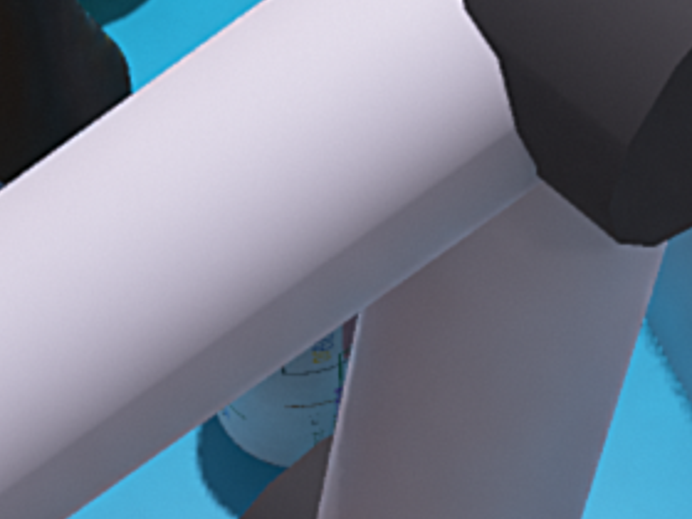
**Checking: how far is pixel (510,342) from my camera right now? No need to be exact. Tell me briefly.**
The camera is 36 in from pixel (510,342).

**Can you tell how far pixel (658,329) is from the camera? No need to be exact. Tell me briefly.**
Roughly 49 in.

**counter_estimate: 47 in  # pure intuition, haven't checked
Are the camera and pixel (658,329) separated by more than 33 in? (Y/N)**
Y

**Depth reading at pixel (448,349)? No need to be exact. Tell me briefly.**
Approximately 36 in.

